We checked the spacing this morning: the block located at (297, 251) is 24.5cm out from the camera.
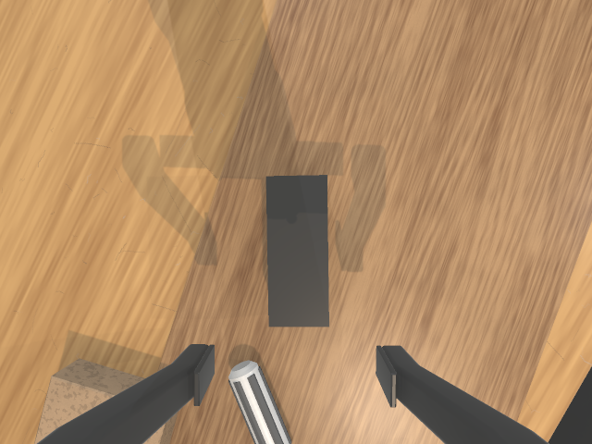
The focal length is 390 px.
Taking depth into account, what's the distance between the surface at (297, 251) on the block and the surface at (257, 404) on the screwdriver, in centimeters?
about 11.6 cm
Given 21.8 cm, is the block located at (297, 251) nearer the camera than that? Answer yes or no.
no
